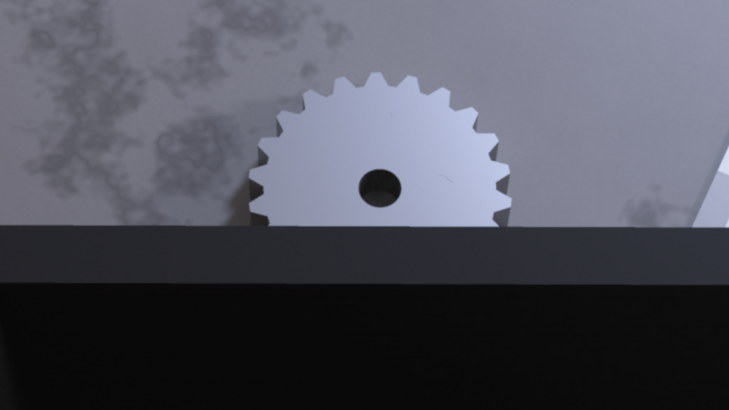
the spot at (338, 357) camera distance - 14.6 inches.
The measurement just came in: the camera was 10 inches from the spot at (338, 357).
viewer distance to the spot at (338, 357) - 10 inches.
